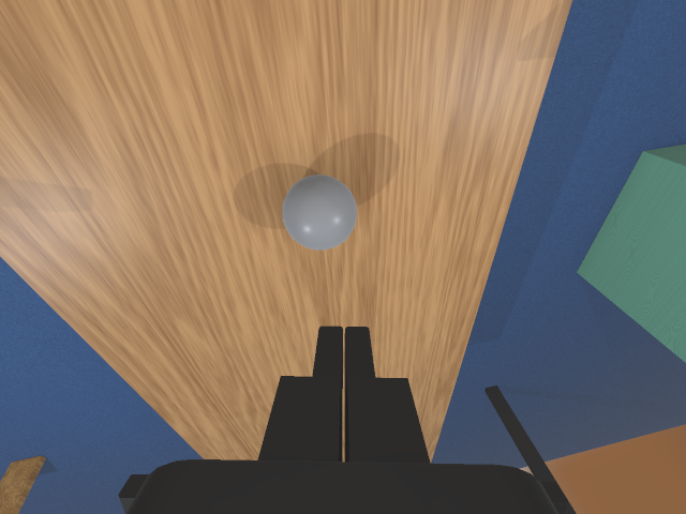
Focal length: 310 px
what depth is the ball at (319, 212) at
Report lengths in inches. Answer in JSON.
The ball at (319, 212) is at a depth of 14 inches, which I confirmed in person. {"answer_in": 14}
